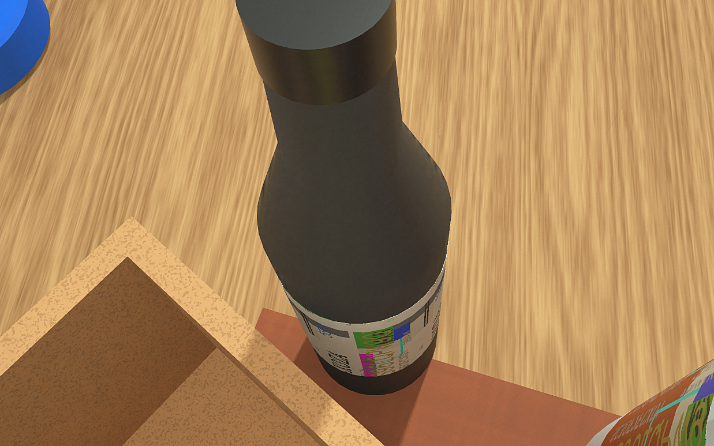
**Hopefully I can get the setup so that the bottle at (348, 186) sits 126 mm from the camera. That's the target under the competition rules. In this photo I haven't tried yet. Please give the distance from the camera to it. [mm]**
Roughly 166 mm from the viewpoint.

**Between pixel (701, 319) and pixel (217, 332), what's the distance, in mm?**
It's about 236 mm.

